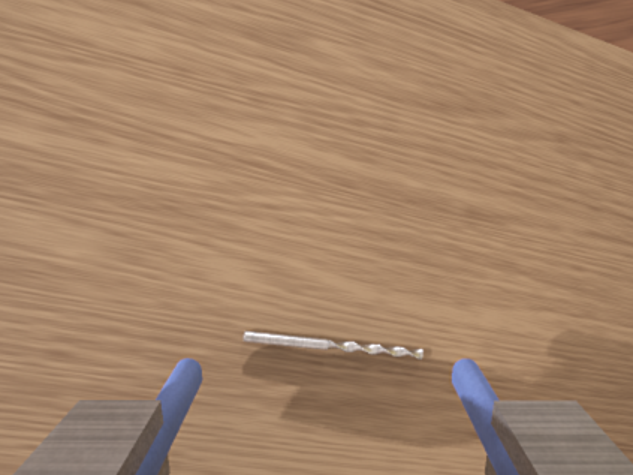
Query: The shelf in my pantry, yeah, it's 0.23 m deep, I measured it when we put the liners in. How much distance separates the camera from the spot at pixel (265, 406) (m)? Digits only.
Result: 0.121
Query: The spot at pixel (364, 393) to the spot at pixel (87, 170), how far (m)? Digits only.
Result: 0.106
